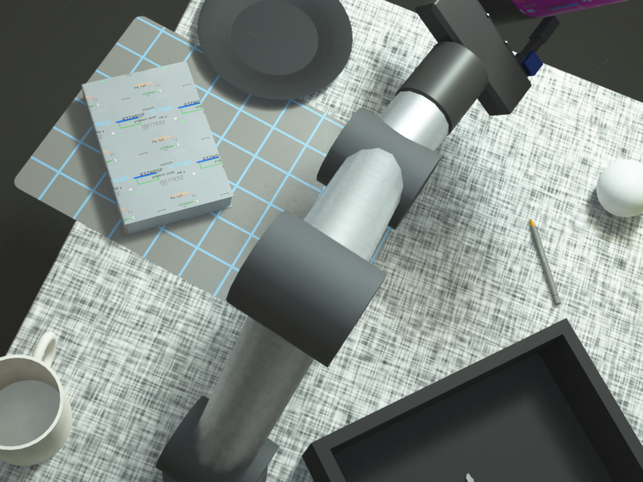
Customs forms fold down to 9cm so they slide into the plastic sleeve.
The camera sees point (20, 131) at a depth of 182cm.
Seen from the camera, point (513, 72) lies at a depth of 95cm.
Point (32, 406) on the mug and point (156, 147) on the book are 30cm apart.
